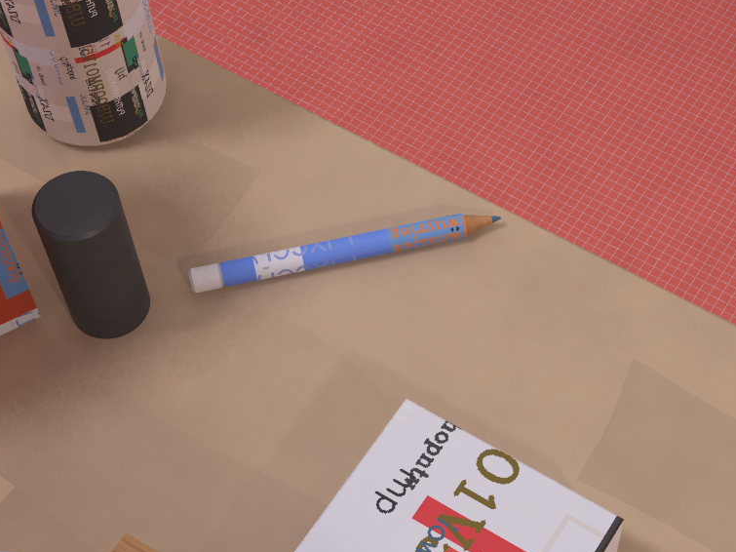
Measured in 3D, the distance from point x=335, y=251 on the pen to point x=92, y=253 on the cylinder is 3.6 in.
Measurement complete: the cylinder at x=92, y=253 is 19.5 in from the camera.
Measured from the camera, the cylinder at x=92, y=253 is 19.5 in away.
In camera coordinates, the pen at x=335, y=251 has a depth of 21.5 in.
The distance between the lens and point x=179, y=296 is 21.5 in.
